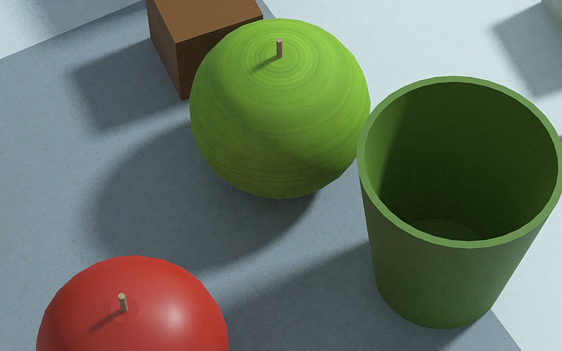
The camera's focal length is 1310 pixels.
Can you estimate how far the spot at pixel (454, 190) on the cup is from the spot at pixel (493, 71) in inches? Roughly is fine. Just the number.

4

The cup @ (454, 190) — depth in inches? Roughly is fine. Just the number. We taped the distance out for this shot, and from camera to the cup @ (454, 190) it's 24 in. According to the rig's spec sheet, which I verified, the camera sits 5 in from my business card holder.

24

